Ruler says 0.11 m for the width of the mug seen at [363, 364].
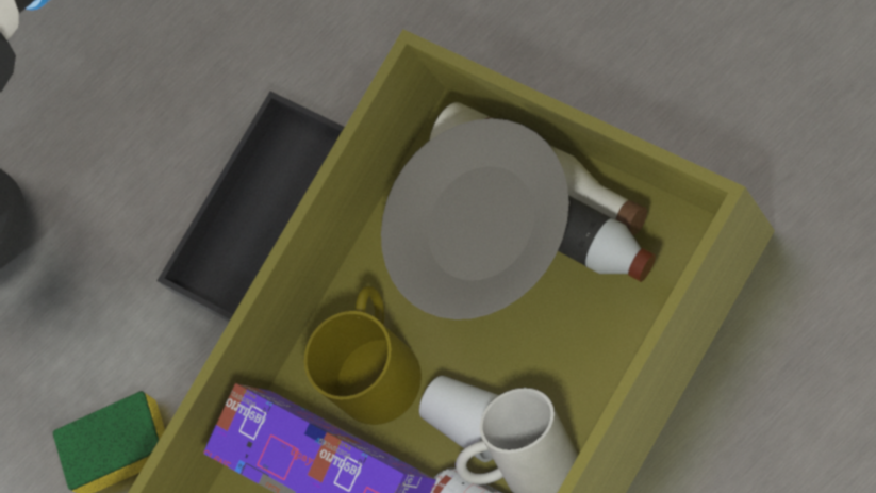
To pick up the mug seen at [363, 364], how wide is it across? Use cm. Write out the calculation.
True span = 11.0 cm (your figure)
There's nothing to calculate: the width is 11.0 cm.
